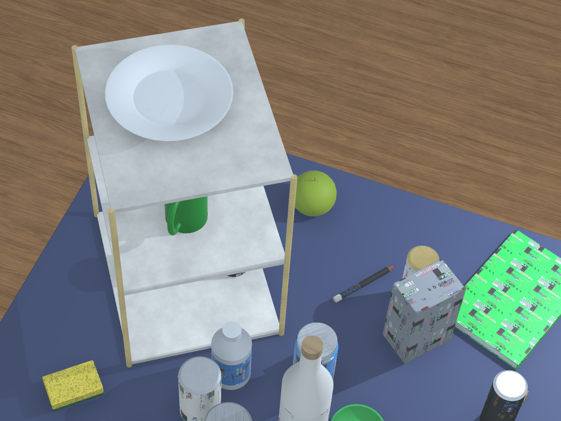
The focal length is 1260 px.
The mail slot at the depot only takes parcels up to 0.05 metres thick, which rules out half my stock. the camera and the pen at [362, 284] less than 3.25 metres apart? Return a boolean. true
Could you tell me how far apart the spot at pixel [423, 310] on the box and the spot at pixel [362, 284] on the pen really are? 0.22 metres
